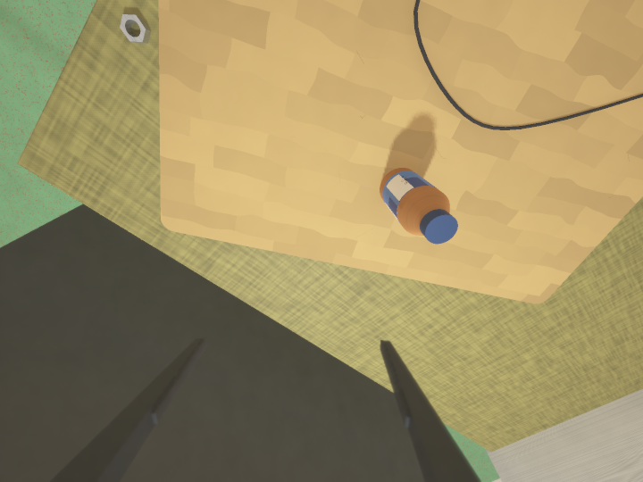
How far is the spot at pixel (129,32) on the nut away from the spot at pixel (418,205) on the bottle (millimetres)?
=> ~312 millimetres.
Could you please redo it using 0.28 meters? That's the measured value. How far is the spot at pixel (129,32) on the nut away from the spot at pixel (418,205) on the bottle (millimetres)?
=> 280 millimetres.
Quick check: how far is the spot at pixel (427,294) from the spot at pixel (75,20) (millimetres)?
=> ~1228 millimetres.
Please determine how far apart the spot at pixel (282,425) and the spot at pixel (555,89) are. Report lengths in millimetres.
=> ~660 millimetres.
